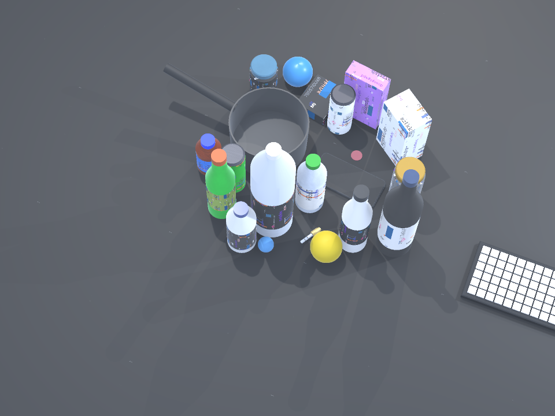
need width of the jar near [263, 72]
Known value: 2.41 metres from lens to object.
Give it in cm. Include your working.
Depth = 241.0 cm (as stated)
Edge pixels: (250, 72), (277, 72)
Apparent size = 277 - 250 = 27 px
Focal length: about 1130 px
Actual size = depth * apparent size / focal length = 241.0 * 27 / 1130 = 5.8 cm
